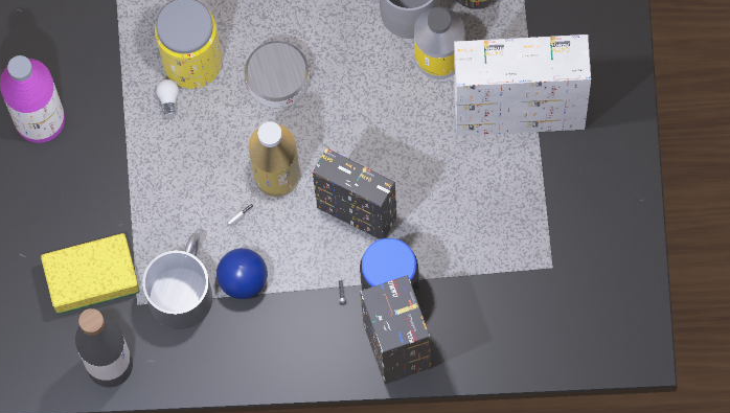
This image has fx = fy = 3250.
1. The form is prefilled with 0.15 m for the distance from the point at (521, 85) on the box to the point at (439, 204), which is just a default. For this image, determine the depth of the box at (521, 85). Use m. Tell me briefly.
Looks like 4.11 m.
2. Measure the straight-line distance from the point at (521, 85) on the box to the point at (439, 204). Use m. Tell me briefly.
It's about 0.24 m.
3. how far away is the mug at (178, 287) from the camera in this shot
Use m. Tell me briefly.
I'd say 4.25 m.
